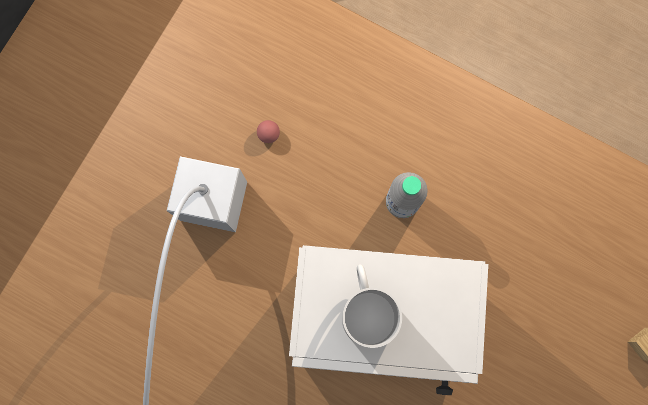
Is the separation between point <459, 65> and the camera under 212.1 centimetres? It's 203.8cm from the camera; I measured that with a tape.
yes
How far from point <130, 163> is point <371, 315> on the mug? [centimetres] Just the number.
54.6
